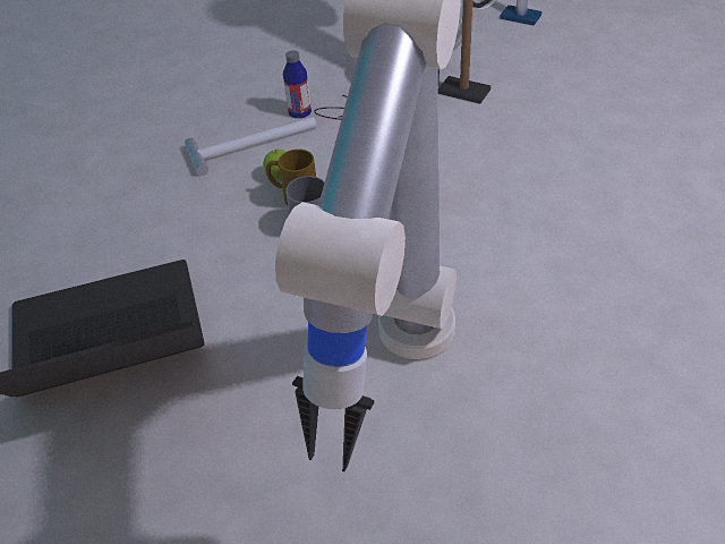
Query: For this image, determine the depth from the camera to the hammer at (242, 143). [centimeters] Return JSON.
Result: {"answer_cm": 174.1}
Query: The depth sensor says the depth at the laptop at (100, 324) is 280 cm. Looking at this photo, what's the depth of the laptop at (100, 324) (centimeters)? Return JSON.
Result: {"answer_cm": 280}
